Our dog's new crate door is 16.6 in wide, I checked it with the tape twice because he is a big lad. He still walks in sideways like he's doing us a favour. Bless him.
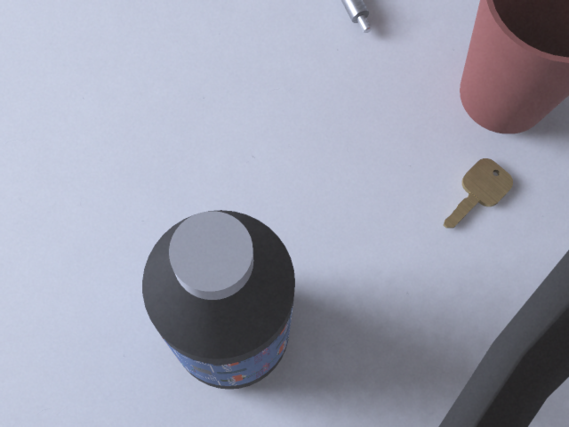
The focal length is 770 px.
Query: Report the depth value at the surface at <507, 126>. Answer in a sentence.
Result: It's roughly 17.5 in from the lens.
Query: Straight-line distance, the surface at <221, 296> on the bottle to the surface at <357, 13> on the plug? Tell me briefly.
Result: Roughly 10 in in a straight line.
